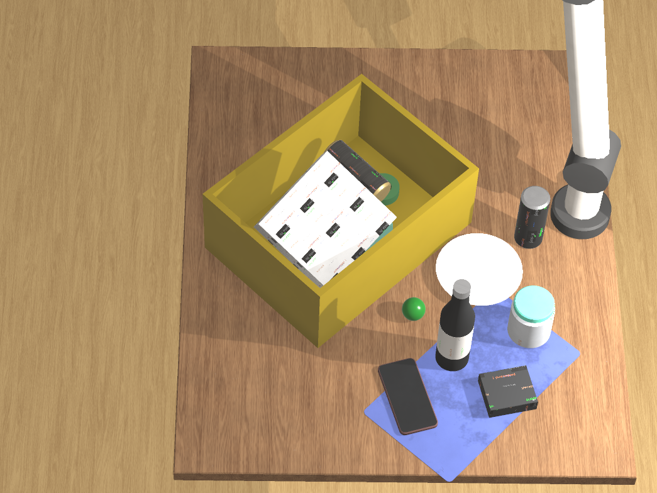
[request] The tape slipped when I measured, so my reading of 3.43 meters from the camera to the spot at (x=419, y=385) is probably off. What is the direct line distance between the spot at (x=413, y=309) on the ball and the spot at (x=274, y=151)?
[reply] 0.38 meters.
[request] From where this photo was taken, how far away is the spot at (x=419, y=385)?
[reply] 3.69 meters.
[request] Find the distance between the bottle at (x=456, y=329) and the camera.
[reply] 3.61 meters.
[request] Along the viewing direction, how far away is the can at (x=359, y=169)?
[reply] 3.82 meters.
